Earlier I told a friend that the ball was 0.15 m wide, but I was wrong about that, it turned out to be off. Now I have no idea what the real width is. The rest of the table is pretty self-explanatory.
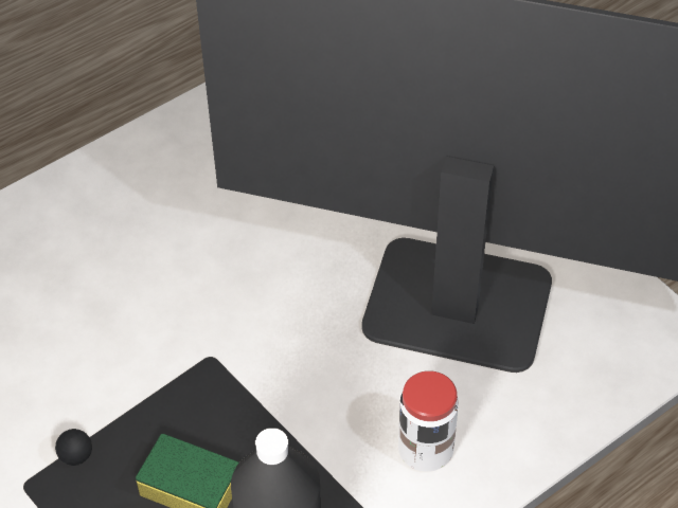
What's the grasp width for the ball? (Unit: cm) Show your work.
Depth ≈ 169.6 cm
Opposite edges: (55, 447), (91, 447)
Size in the image = 91 - 55 = 36 px
Focal length ≈ 1460 px
Real size = depth * size in the image / focal length = 169.6 * 36 / 1460 = 4.2 cm
